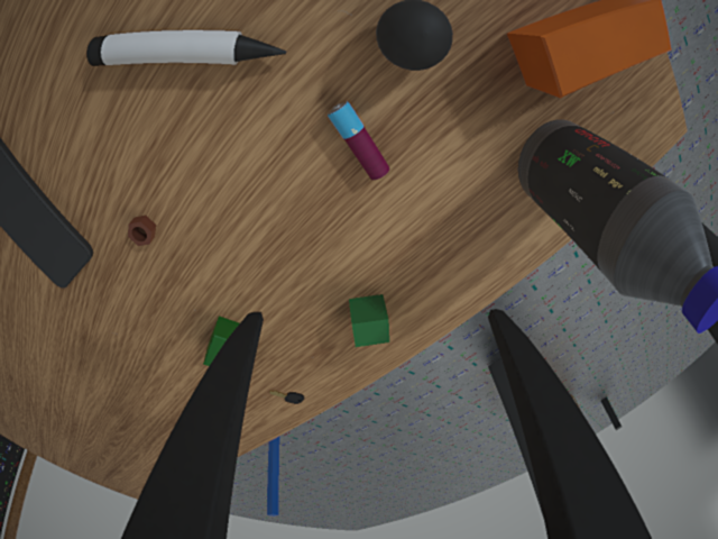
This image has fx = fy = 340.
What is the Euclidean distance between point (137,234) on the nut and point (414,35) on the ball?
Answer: I get 22.4 centimetres.
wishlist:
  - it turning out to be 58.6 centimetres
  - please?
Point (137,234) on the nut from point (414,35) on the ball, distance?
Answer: ~22.4 centimetres
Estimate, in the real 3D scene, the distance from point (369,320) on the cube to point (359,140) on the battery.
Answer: That's roughly 13.4 centimetres.
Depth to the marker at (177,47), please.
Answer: 13.6 centimetres from the camera.
